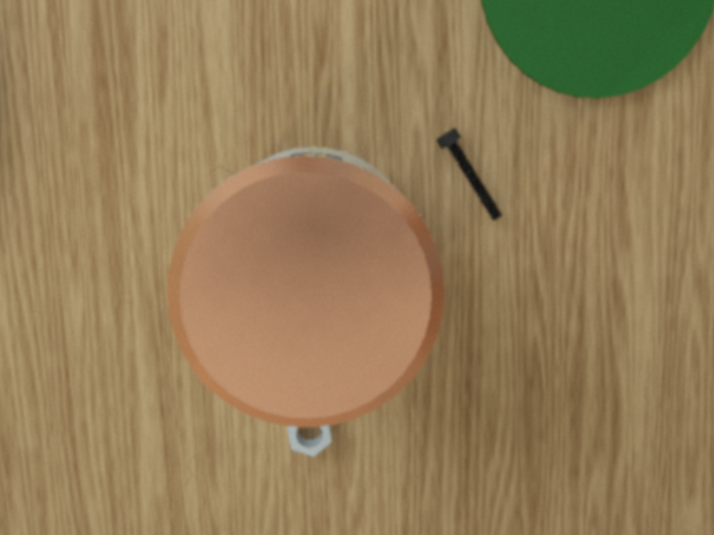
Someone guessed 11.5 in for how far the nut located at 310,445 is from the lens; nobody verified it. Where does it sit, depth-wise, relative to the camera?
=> 13.4 in.
